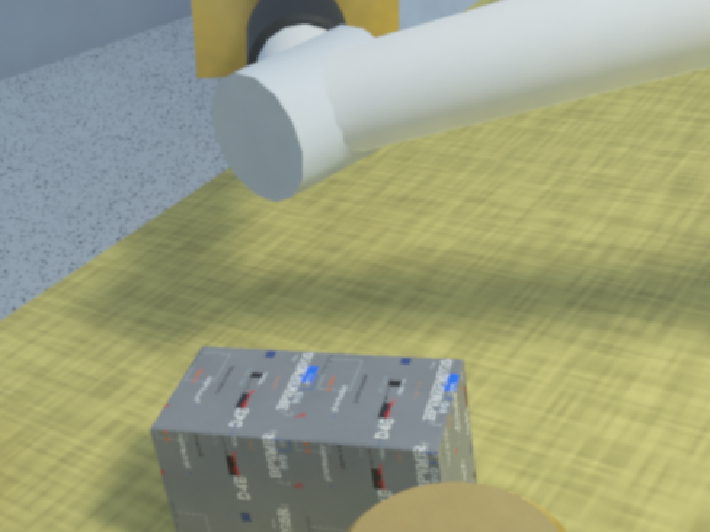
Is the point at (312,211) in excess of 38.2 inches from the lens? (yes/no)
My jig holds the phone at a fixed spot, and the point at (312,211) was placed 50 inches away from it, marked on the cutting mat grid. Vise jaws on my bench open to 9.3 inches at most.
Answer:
Yes.
